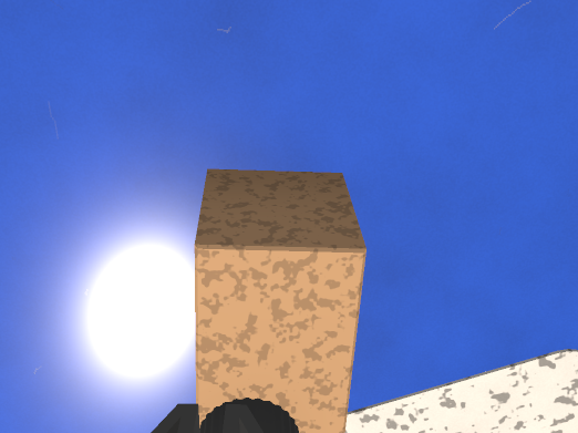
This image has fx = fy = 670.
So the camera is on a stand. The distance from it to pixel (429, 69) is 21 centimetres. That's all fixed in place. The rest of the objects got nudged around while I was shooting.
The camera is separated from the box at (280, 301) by 18 centimetres.
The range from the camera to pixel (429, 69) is 21 centimetres.
